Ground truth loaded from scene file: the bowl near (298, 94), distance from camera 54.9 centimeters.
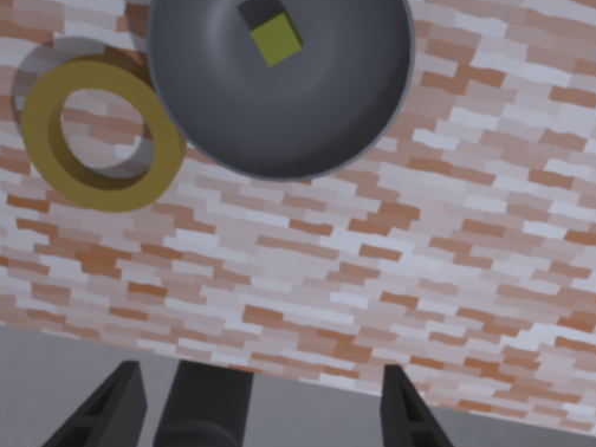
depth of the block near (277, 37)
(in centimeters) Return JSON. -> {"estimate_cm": 49.3}
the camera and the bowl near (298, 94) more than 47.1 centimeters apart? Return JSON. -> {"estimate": true}
